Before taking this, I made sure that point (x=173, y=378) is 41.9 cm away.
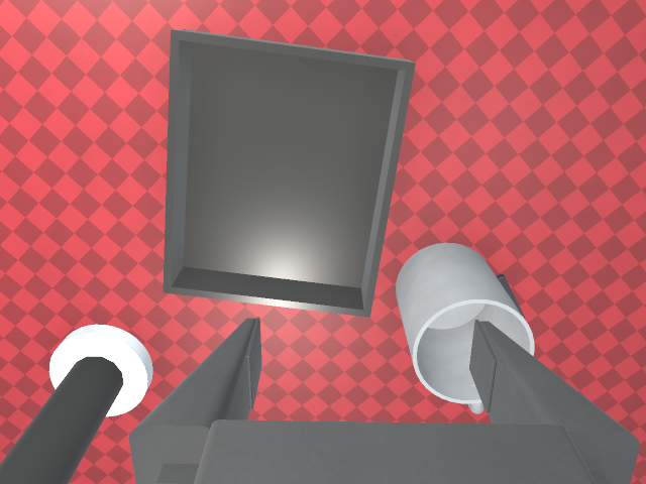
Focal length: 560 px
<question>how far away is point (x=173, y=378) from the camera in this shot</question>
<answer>41.9 cm</answer>
